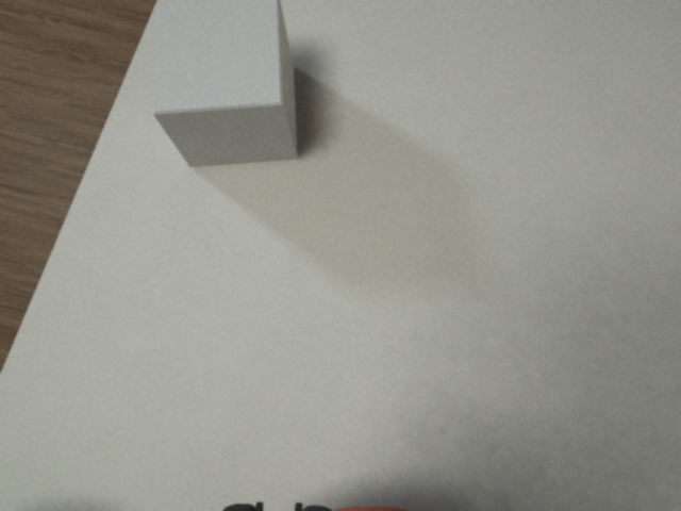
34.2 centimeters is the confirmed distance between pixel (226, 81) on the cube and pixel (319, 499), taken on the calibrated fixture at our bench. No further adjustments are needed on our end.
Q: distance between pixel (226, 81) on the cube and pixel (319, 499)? 34.2 centimeters
